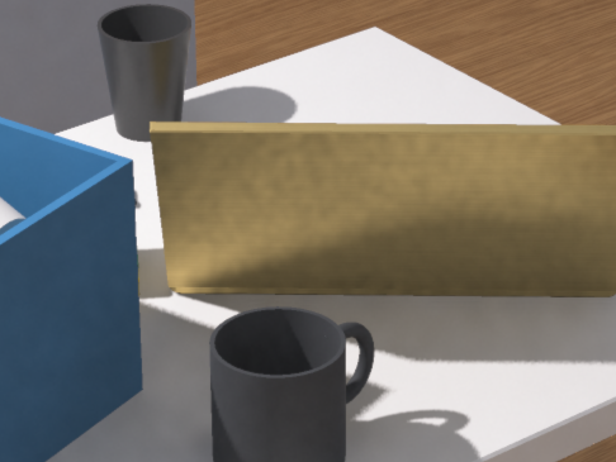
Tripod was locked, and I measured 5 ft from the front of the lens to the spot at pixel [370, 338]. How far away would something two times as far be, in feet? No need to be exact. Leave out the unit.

10

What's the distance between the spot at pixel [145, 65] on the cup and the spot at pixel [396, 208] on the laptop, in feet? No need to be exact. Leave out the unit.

1

